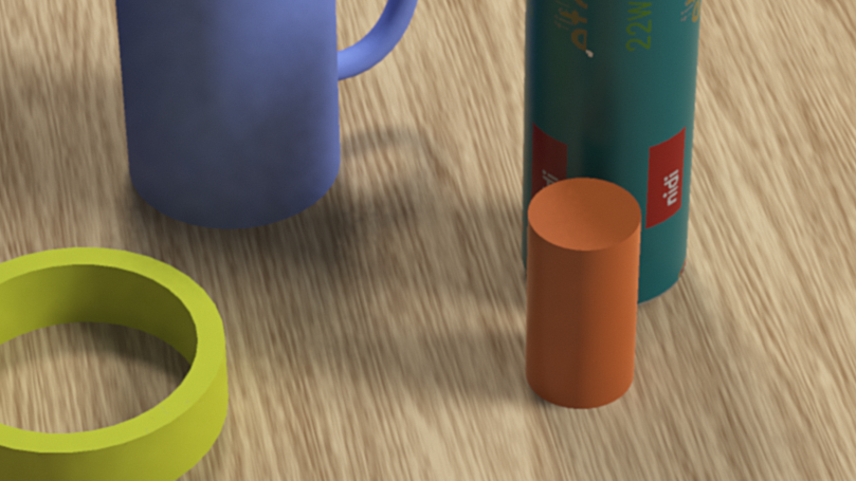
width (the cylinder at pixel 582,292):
33 mm
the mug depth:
1016 mm
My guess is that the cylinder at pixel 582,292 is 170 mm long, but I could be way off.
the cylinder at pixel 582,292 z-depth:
972 mm
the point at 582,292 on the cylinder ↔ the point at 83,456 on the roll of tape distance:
154 mm
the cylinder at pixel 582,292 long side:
72 mm
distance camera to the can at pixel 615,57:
969 mm
